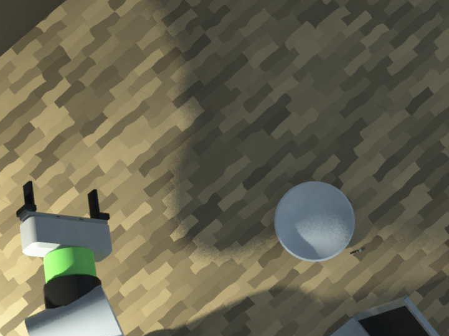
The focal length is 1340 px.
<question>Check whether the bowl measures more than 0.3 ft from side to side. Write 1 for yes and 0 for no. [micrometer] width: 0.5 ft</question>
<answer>1</answer>
